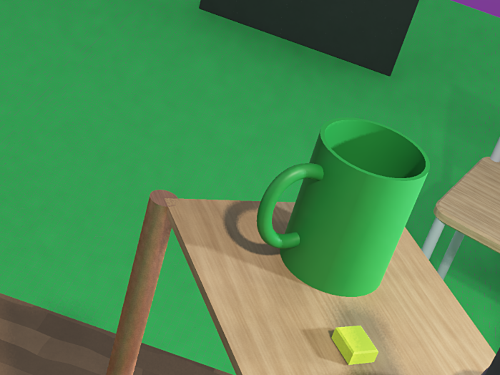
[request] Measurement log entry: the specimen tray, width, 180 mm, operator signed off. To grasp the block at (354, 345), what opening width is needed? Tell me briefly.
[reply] The span of the block at (354, 345) from edge to edge is 20 mm.
